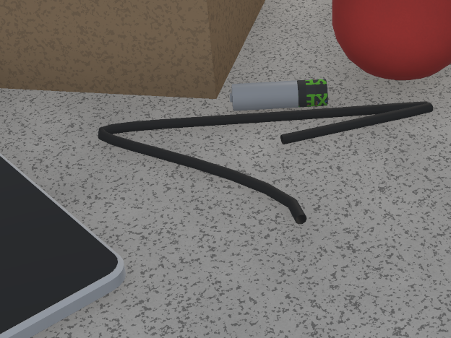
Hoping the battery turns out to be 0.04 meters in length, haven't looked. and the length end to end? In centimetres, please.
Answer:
Around 5.1 cm, longest side.
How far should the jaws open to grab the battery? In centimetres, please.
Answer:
It measures about 1.4 cm.
